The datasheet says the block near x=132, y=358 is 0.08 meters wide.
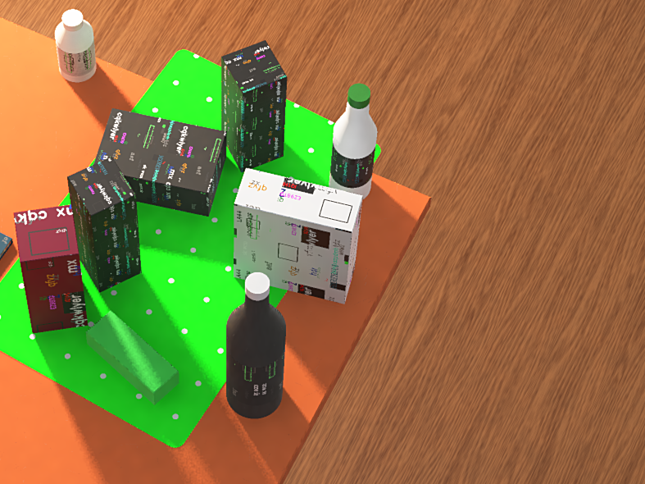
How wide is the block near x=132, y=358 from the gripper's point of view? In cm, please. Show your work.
True span = 8.0 cm, as given
No estimate is needed, so the answer is 8.0 cm.
